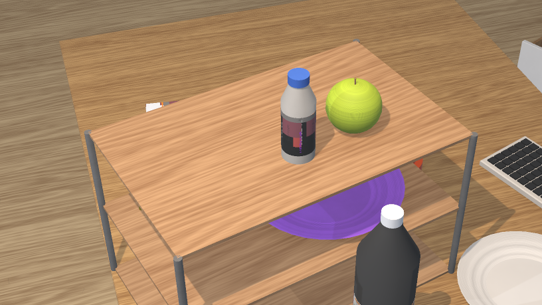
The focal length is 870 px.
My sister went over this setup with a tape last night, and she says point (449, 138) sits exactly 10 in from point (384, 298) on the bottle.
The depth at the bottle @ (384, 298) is 44.9 in.
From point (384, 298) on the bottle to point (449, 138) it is 10 in.
